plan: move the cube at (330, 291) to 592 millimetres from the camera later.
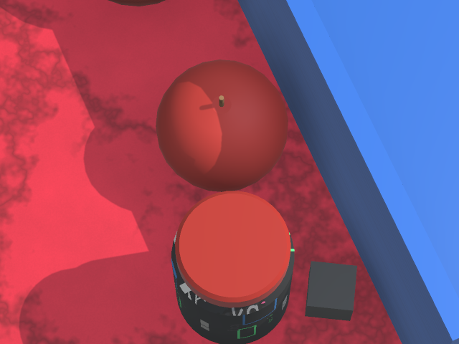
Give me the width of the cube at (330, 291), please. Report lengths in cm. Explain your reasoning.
Distance ≈ 84.1 cm
Endpoints: (308, 288), (354, 293)
Size in pixels = √((354 - 308)² + (293 - 288)²) = 46 px
Focal length ≈ 1600 px
Real size = distance · size in pixels / focal length = 84.1 · 46 / 1600 = 2.4 cm
